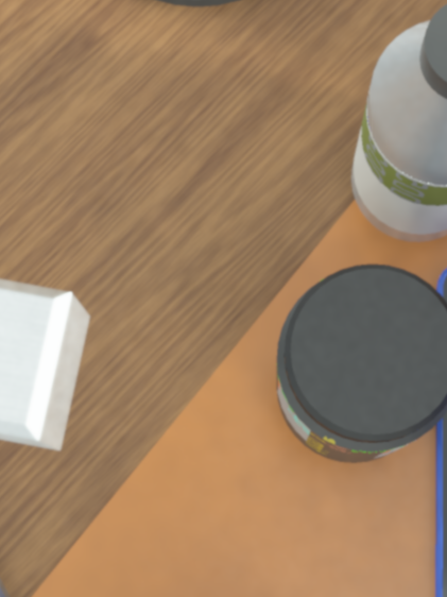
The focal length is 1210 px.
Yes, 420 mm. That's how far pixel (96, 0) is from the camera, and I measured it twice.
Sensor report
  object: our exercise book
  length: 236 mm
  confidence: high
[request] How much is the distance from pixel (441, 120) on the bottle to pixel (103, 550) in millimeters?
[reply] It comes to 177 mm.
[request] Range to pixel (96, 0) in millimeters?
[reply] It's 420 mm, as stated.
